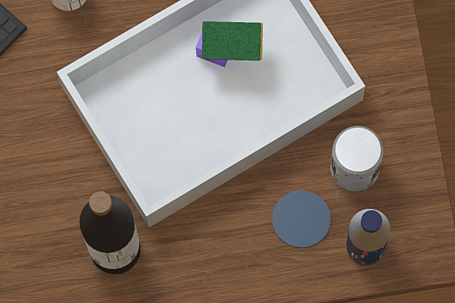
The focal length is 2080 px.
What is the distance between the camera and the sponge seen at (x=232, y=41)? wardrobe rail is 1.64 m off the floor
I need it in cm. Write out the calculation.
Actual size ~ 9.0 cm
Endpoints: (202, 40), (262, 41)
Apparent size = sqrt((262 - 202)**2 + (41 - 40)**2) = 60 px
Depth = focal length * actual size / apparent size = 2080 * 9.0 / 60 = 312.0 cm
